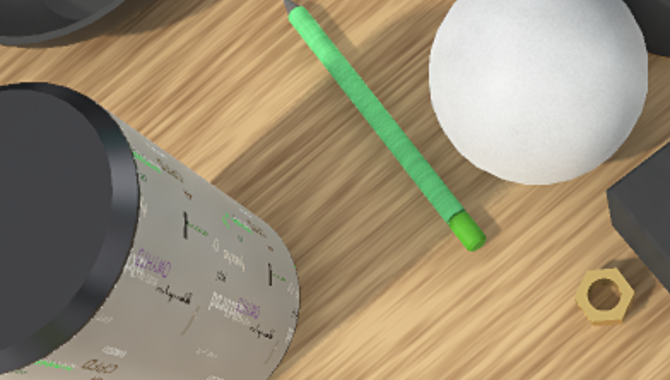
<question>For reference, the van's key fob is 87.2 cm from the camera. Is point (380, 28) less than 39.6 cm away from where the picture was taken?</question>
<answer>Yes</answer>
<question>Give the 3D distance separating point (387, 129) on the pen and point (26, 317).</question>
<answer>14.2 cm</answer>
